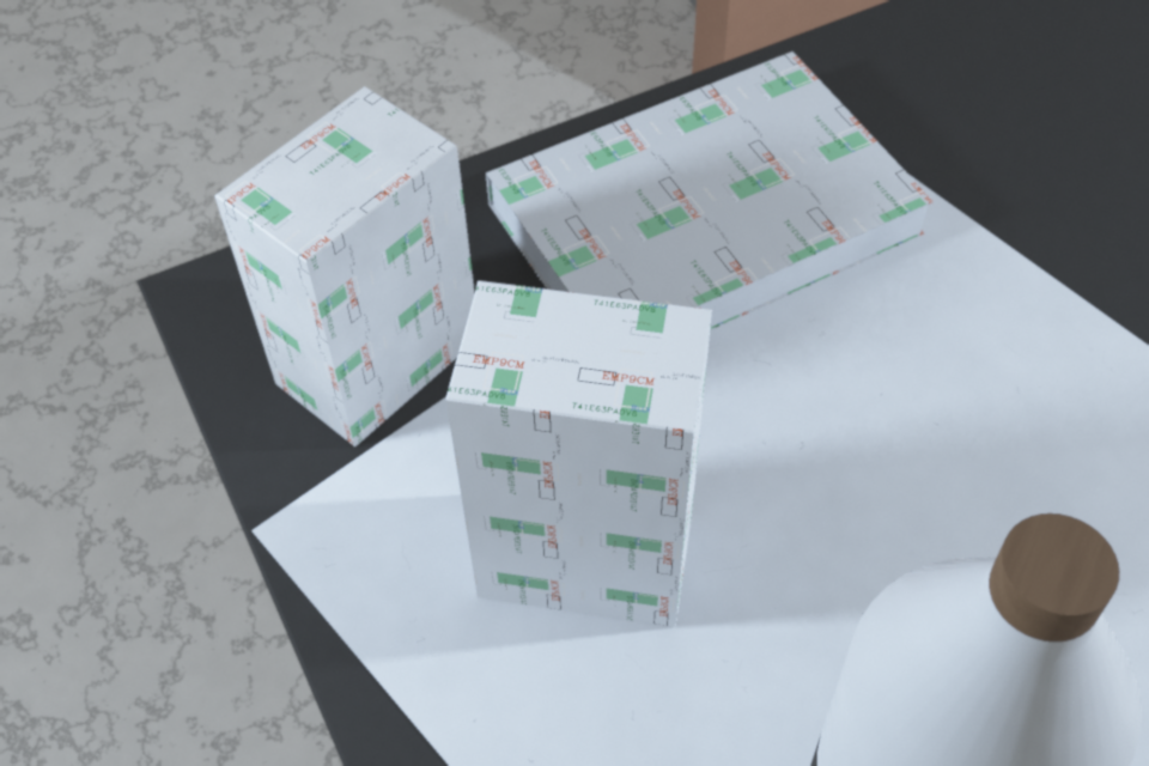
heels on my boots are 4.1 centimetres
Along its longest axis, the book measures 22.1 centimetres.
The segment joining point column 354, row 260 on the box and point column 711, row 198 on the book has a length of 24.8 centimetres.
